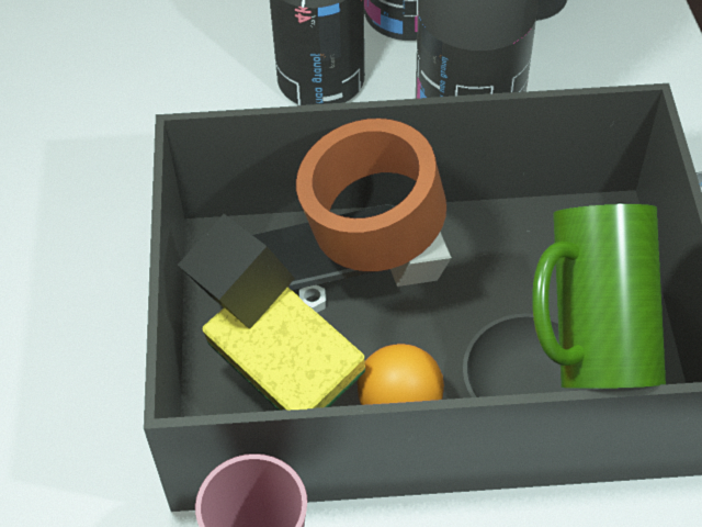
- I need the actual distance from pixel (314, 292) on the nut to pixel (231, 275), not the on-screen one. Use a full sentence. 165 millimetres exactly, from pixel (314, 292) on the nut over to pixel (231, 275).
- Measured in 3D, the distance from pixel (314, 292) on the nut to pixel (231, 275) is 165 millimetres.
